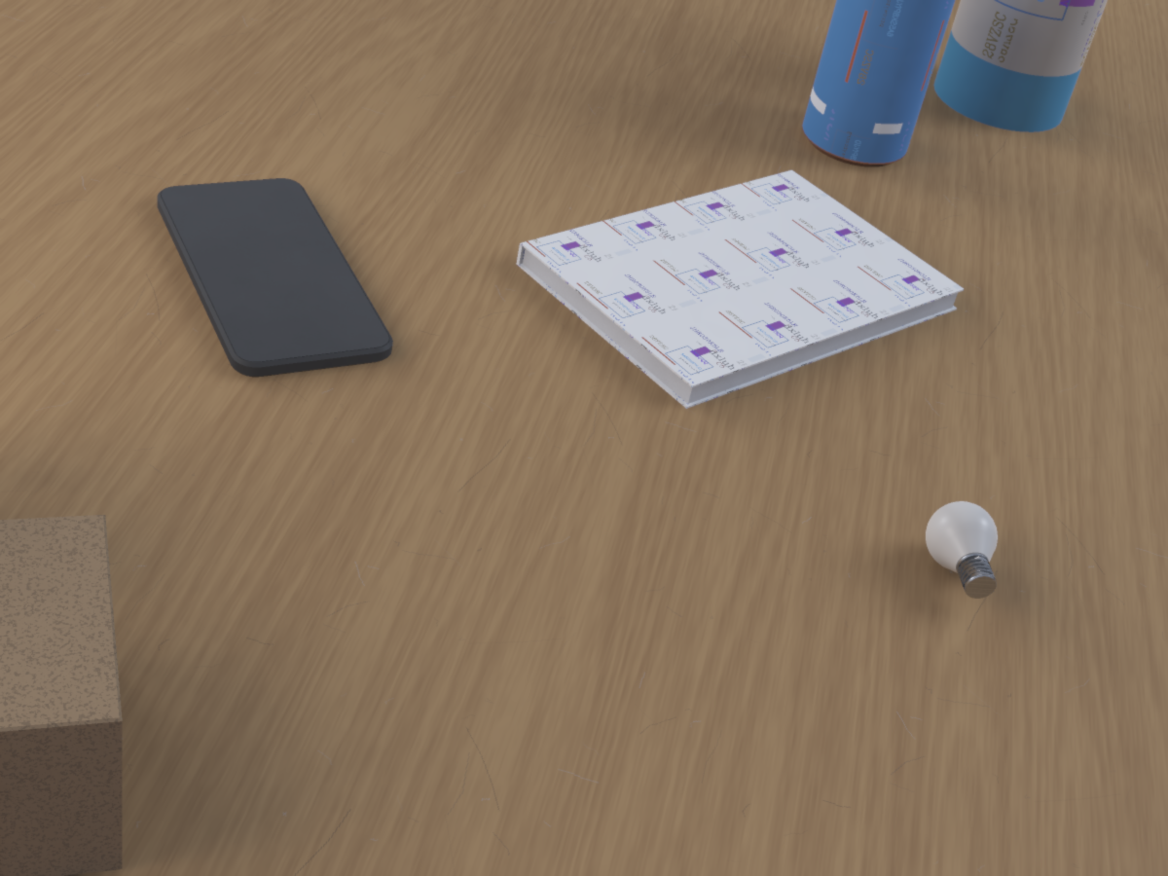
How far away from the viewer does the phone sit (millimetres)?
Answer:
801 millimeters
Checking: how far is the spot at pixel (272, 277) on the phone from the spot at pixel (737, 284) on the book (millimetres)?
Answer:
234 millimeters
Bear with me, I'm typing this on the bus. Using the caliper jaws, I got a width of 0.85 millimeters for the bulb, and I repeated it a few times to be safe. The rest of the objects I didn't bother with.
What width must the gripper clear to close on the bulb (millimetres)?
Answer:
I think there's been a mix-up: it looks like 27 millimeters, not 0.85 millimeters.
